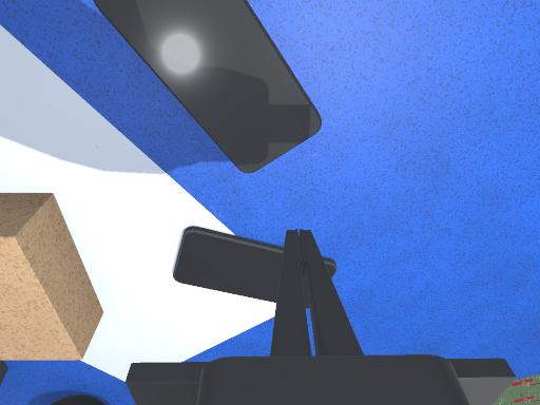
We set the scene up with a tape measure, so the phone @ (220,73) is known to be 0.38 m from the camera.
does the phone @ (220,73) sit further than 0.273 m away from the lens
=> Yes.
